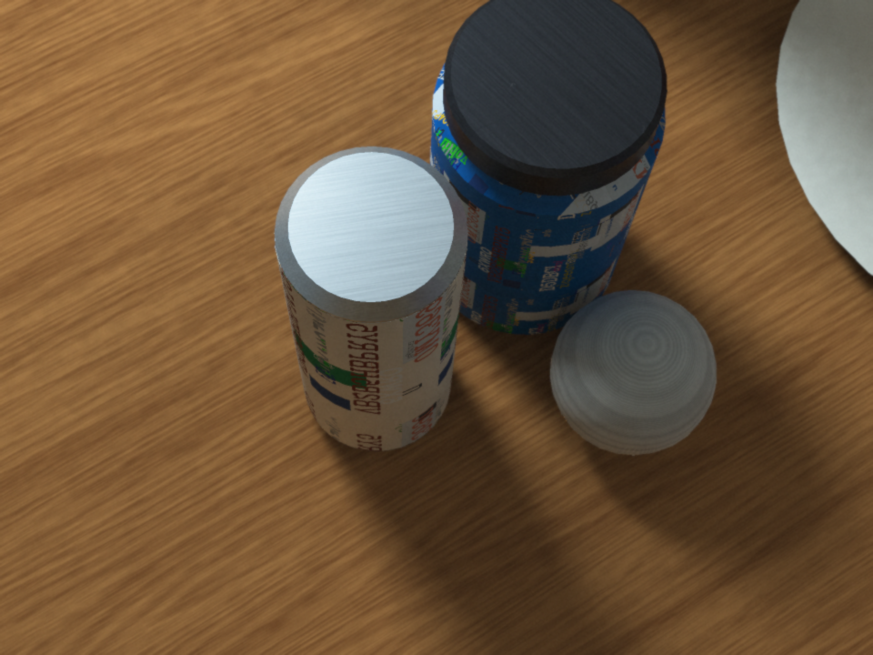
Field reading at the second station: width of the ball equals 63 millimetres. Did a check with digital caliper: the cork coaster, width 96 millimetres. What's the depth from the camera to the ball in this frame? about 500 millimetres
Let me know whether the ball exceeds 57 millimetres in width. yes
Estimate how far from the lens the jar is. about 441 millimetres
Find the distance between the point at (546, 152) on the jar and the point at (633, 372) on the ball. about 102 millimetres
